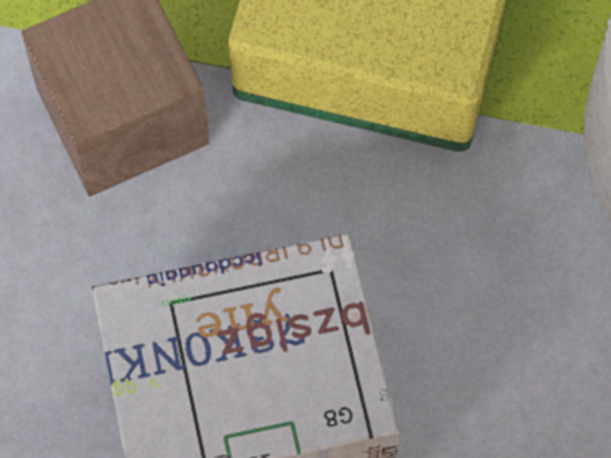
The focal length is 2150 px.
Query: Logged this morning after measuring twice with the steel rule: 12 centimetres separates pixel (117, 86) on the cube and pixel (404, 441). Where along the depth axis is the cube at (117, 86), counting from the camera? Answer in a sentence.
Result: The camera sees the cube at (117, 86) at a depth of 56.2 centimetres.
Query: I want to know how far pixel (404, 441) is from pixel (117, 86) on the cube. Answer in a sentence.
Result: A string stretched from pixel (117, 86) on the cube to pixel (404, 441) would measure 12 centimetres.
